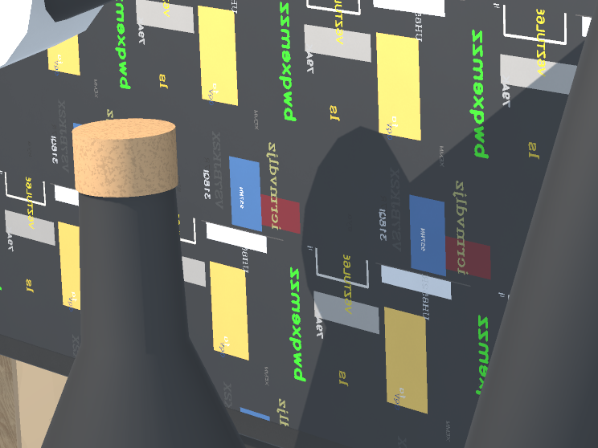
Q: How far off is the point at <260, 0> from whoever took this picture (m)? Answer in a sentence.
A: The camera sees the point at <260, 0> at a depth of 1.151 meters.
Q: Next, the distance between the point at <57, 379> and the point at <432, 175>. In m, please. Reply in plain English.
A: Straight-line distance, the point at <57, 379> to the point at <432, 175>: 1.234 meters.
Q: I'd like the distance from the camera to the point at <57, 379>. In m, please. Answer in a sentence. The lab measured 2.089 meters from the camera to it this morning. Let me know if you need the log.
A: The point at <57, 379> sits 2.089 meters from the camera.
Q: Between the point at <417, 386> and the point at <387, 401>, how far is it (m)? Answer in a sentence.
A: Measured in 3D, the distance from the point at <387, 401> to the point at <417, 386> is 0.02 meters.
